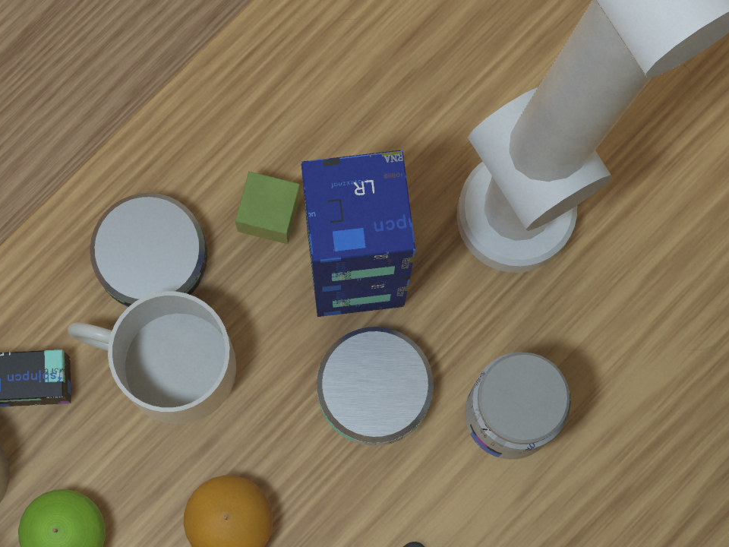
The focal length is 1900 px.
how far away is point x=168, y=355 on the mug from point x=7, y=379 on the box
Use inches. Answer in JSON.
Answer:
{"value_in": 4.8}
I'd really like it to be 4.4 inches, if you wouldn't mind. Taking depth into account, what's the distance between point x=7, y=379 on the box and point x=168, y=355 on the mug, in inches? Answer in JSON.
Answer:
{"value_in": 4.8}
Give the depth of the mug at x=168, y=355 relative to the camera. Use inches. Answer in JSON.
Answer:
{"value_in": 55.6}
